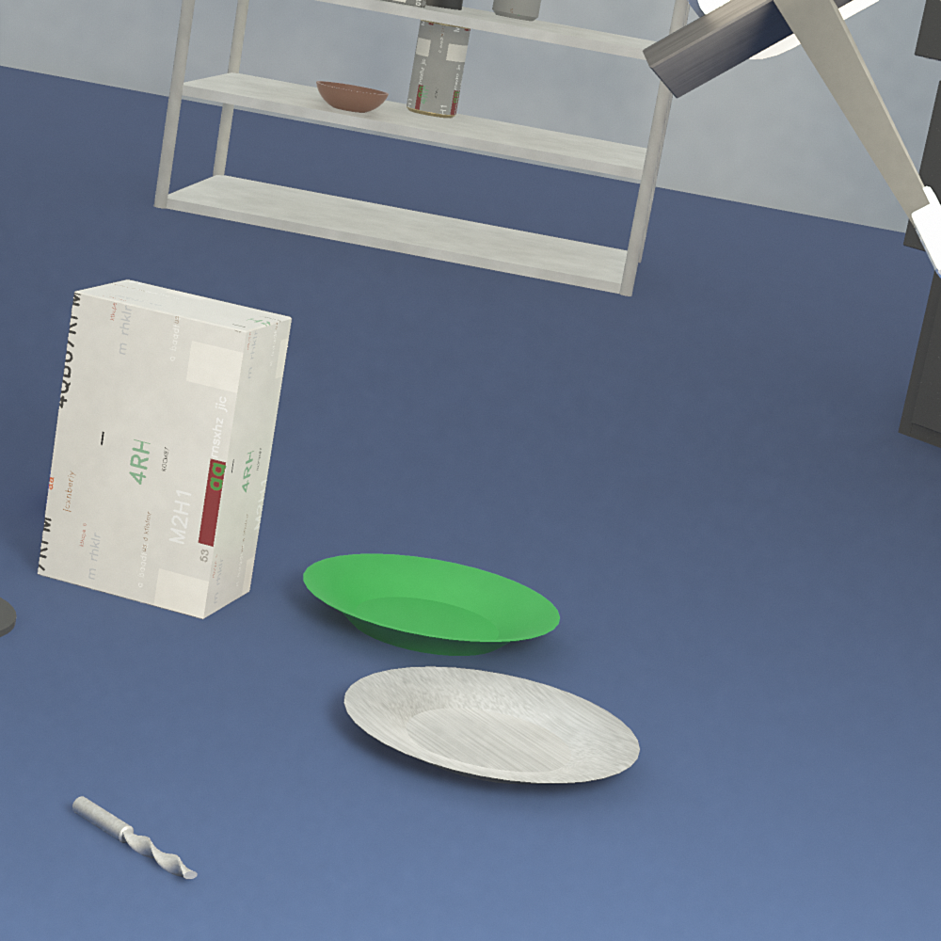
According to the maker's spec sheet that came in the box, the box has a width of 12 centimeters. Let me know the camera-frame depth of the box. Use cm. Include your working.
Physical size = 12.0 cm (as stated)
Edge pixels: (56, 432), (268, 465)
Size in the image = √((268 - 56)² + (465 - 432)²) = 215 px
Focal length ≈ 2190 px
Distance from the camera = focal length · physical size / size in the image = 2190 · 12.0 / 215 = 122.2 cm
